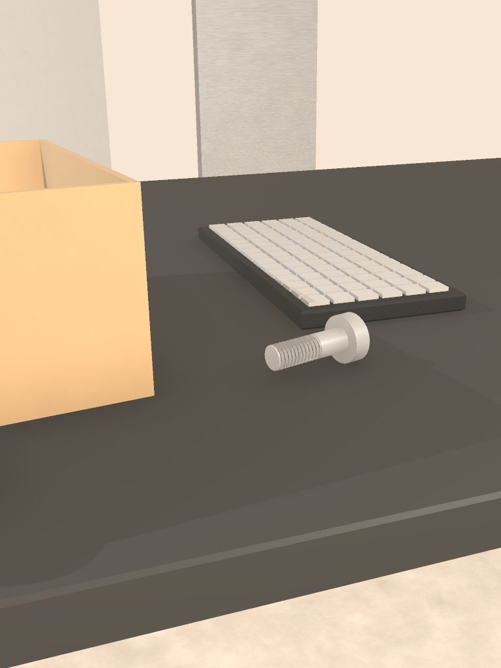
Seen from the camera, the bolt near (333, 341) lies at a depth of 45.5 cm.
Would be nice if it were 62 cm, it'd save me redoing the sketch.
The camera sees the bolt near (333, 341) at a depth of 45.5 cm.
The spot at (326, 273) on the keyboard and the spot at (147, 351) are 22.6 cm apart.
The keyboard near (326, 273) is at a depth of 60.5 cm.
